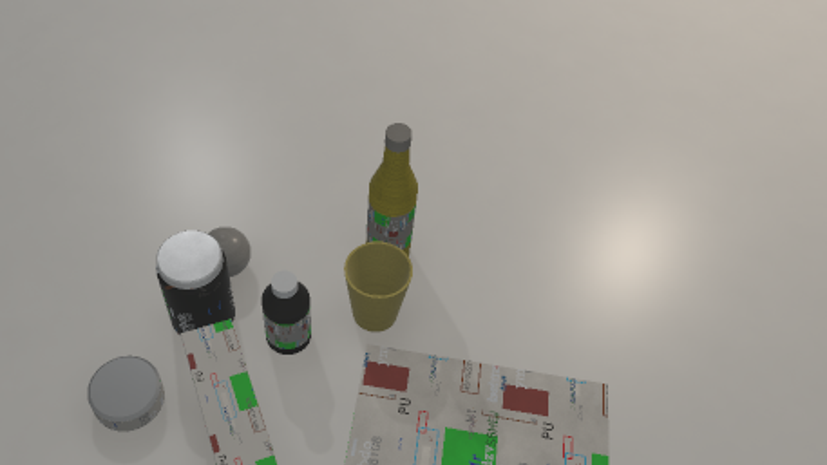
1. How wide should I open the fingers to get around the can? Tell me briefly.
The can: about 8.2 centimetres.
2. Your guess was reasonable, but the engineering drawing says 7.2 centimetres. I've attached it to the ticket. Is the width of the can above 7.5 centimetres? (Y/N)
N
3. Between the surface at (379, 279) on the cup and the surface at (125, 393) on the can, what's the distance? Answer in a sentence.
I get 29.8 centimetres.
